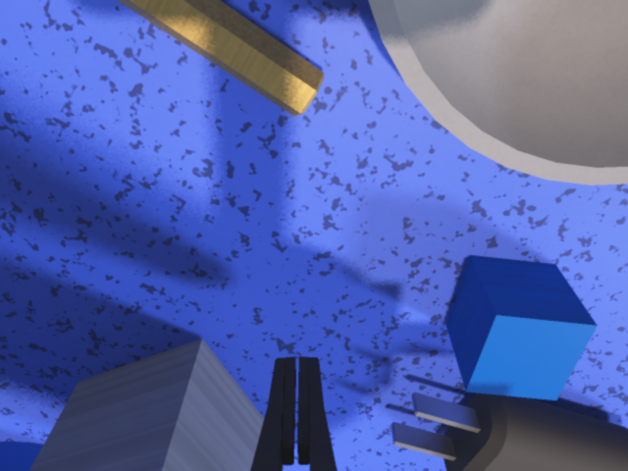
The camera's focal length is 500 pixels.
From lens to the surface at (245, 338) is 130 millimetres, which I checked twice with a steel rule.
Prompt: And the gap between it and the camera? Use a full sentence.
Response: The camera is separated from the surface at (245, 338) by 130 millimetres.

